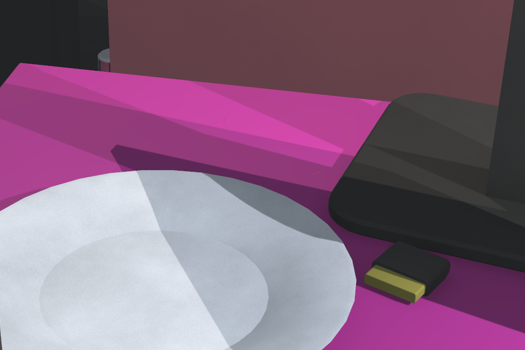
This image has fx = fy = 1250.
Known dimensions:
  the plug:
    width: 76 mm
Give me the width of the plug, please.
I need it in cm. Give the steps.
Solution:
Real span ≈ 7.6 cm (from the question)
No estimate is needed, so the answer is 7.6 cm.
